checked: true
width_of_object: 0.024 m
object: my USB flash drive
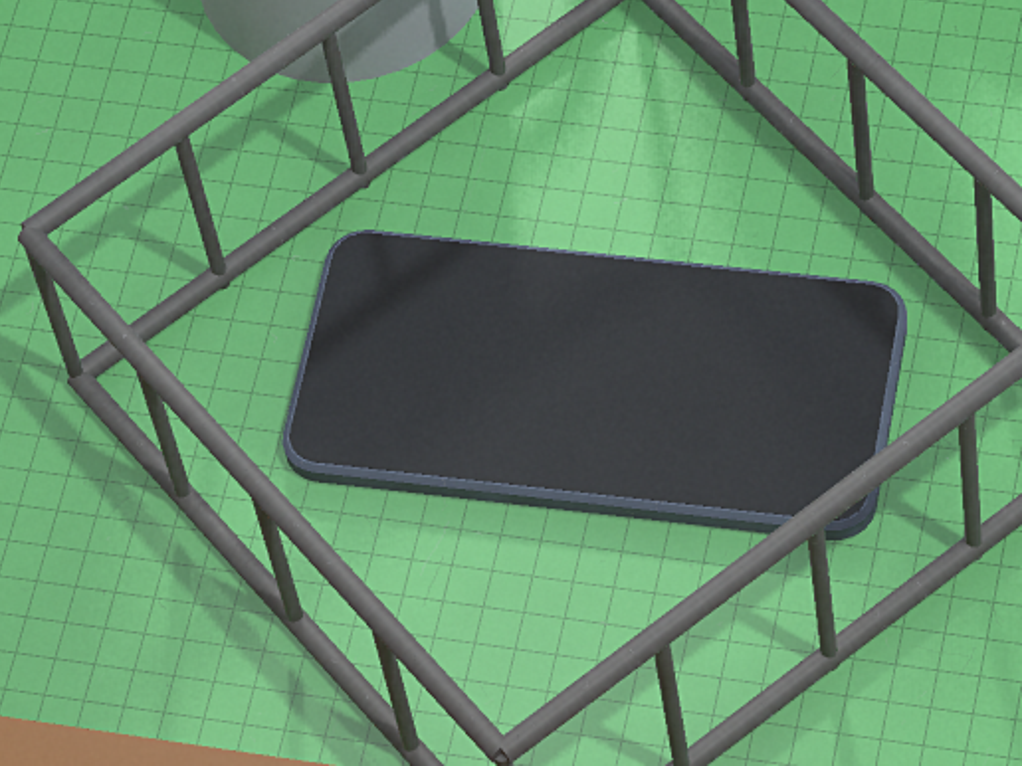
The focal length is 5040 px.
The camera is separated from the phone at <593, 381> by 1.28 m.
